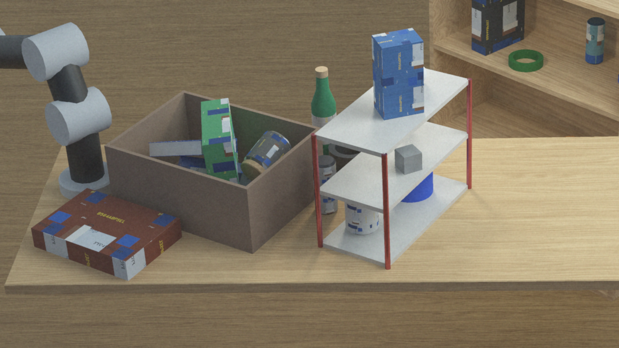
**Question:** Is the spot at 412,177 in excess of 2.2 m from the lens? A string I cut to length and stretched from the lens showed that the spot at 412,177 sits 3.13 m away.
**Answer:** Yep.

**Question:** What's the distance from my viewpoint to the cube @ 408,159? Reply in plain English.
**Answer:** It's 3.12 m away.

